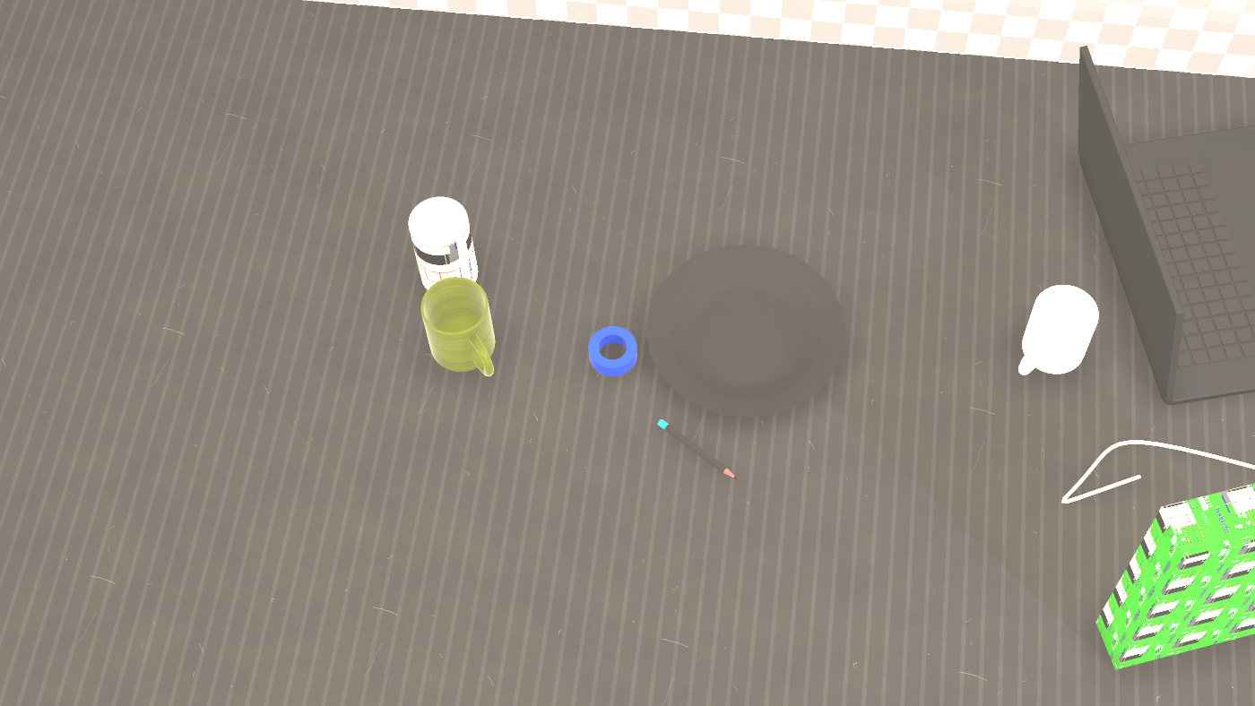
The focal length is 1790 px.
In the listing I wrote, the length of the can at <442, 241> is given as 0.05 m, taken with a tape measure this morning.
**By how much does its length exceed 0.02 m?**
0.03 m

